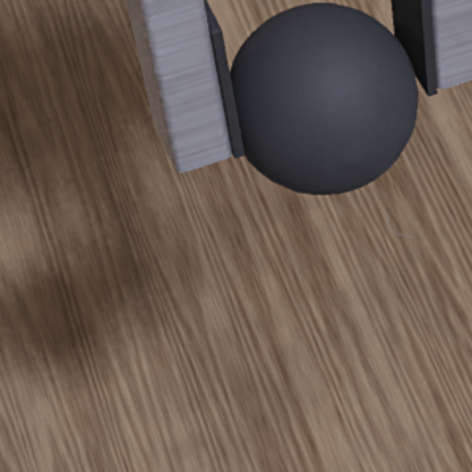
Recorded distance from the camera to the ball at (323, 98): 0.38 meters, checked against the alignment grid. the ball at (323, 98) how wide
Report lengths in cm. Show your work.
Depth: about 38.0 cm (from the question)
Opposite edges: (238, 113), (416, 82)
Apparent size = sqrt((416 - 238)^2 + (113 - 82)^2) = 181 px
Focal length: about 1770 px
Physical size = depth * apparent size / focal length = 38.0 * 181 / 1770 = 3.9 cm
